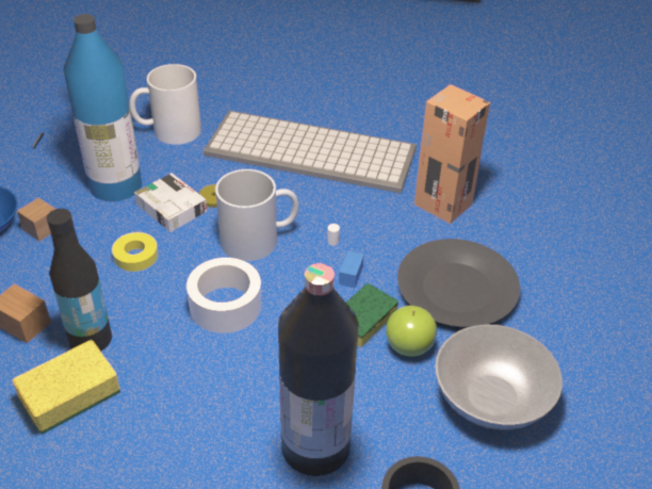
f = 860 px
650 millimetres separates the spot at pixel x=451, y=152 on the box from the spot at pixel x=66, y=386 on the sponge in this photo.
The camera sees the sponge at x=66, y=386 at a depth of 1094 millimetres.
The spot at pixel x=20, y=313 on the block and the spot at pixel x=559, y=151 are 953 millimetres apart.
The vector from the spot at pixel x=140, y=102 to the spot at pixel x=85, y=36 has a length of 389 millimetres.
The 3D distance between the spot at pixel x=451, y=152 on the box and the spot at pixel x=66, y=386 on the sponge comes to 650 millimetres.
